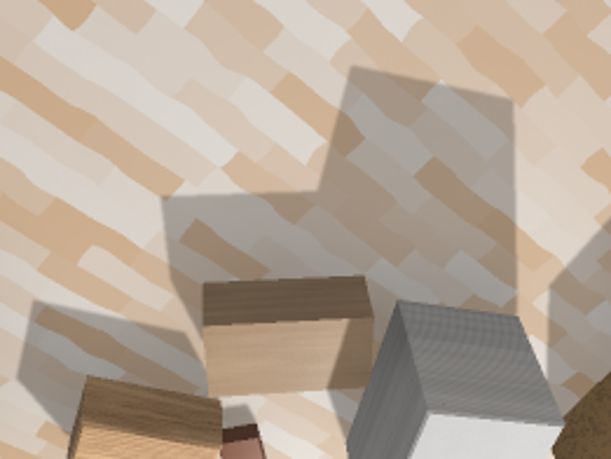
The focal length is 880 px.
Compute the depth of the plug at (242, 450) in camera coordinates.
32 centimeters
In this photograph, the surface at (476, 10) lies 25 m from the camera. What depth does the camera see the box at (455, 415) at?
25 centimeters
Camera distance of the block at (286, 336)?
27 centimeters
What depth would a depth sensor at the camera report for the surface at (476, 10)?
Roughly 25 centimeters. The 25 m figure must have the wrong number or unit.
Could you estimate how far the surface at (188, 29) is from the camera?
24 centimeters
